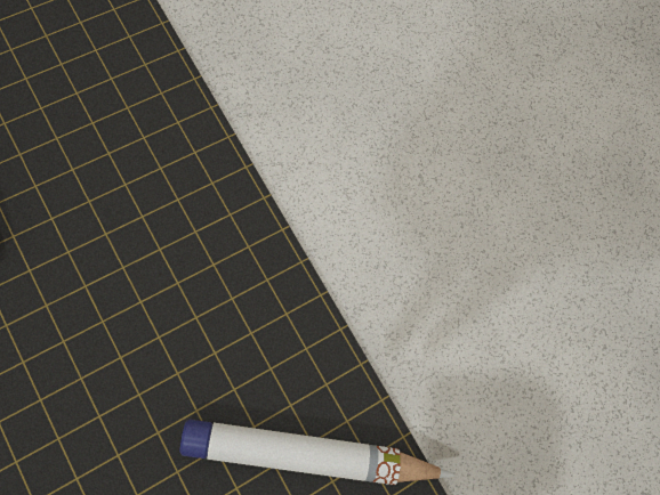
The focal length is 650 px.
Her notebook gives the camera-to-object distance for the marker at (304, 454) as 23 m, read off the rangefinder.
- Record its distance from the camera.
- Roughly 23.1 cm. The 23 m figure must have the wrong number or unit.
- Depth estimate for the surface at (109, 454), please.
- About 23.5 cm from the camera.
